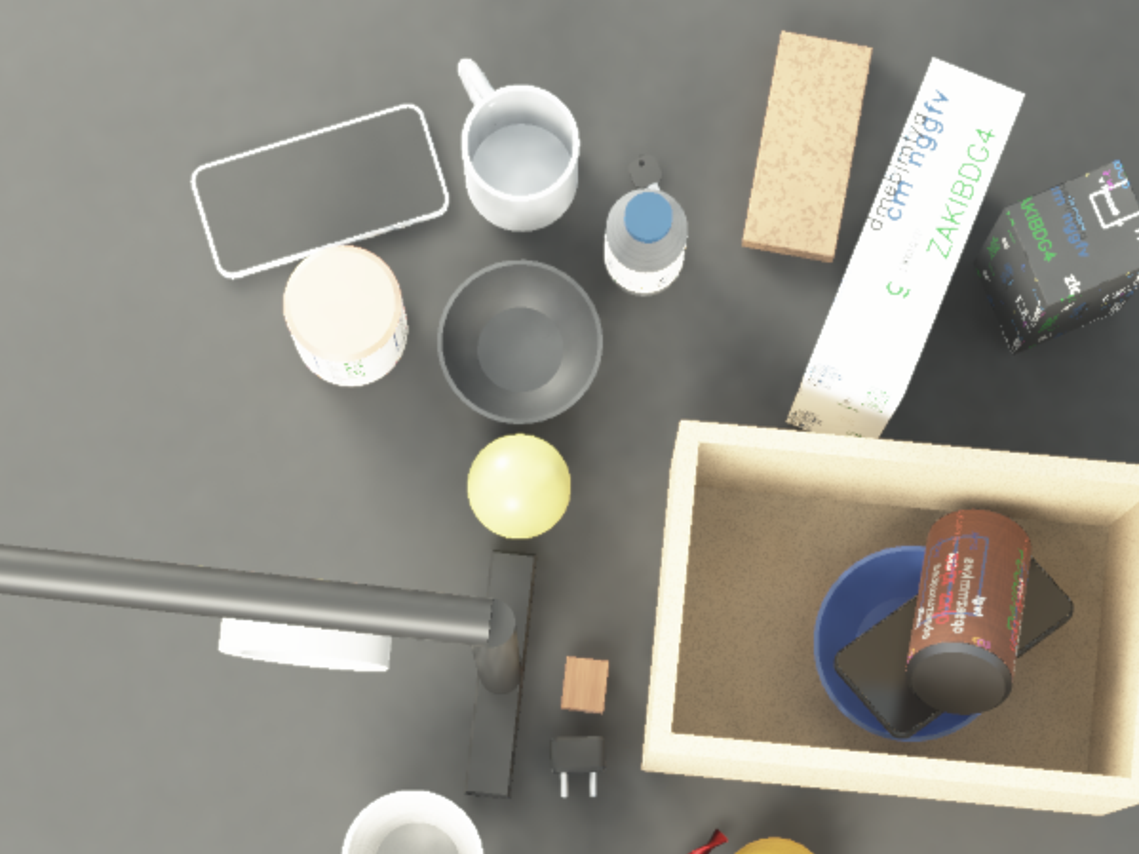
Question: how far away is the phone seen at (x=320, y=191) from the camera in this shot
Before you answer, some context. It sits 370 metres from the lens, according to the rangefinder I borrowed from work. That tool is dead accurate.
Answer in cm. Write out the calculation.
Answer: 370 metres can't be right, so I'll go by the picture.
Actual size ≈ 15.7 cm
Edges: (206, 225), (435, 156)
Size in the image = √((435 − 206)² + (225 − 156)²) = 239 px
Focal length ≈ 4090 px
Depth = focal length × actual size / size in the image = 4090 × 15.7 / 239 = 268.7 cm
